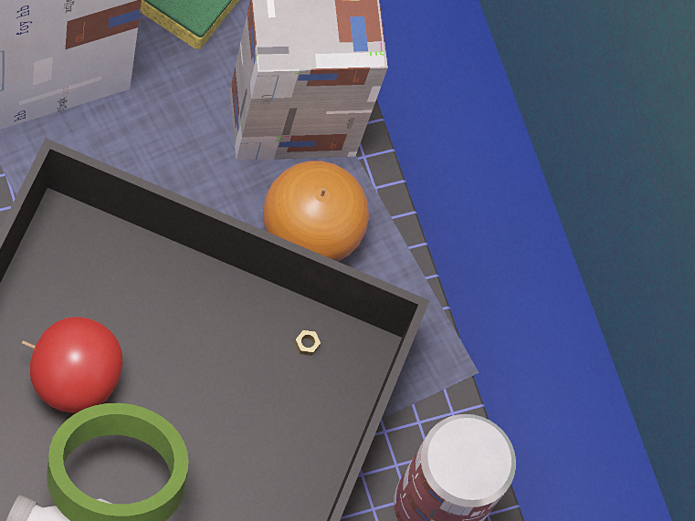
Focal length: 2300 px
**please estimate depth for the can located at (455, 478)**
1.56 m

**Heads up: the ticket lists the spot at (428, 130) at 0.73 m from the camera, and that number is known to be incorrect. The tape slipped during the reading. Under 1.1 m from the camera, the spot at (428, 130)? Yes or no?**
No

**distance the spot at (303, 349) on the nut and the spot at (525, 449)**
0.71 m

